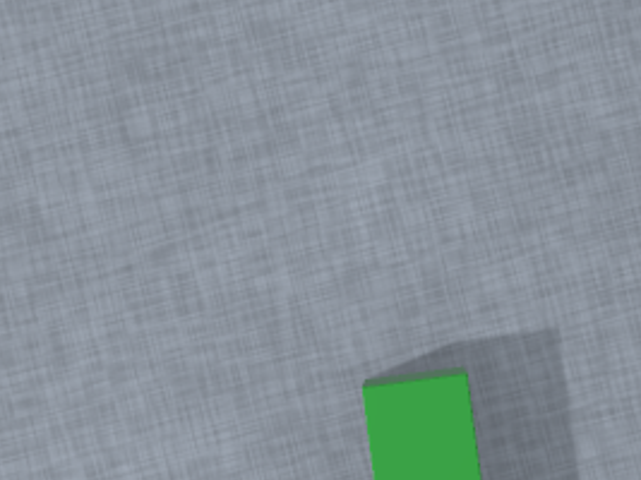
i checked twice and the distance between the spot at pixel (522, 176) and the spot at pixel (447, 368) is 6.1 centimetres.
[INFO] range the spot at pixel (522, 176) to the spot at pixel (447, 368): 6.1 centimetres
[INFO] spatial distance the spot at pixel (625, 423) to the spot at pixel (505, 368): 3.9 centimetres
